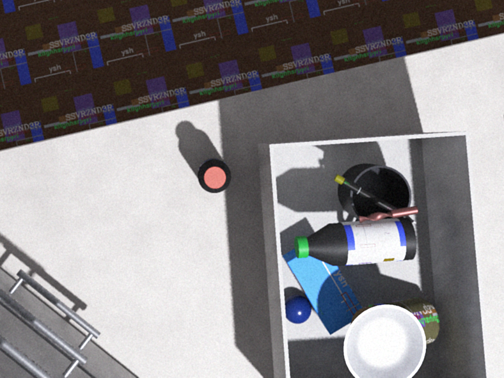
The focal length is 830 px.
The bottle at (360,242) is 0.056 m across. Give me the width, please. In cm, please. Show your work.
Real size = 5.6 cm (given)
There's nothing to calculate: the width is 5.6 cm.
